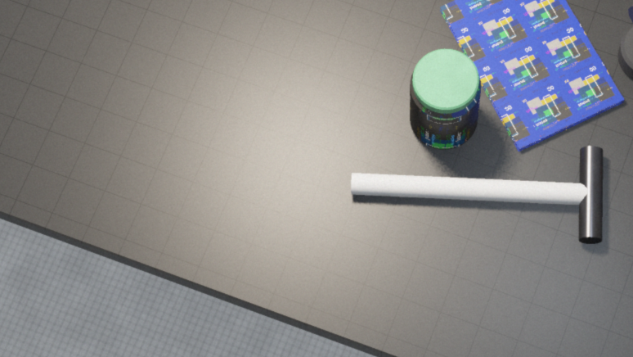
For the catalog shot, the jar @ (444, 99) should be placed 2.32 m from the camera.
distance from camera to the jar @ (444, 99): 1.91 m
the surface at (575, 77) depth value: 2.03 m
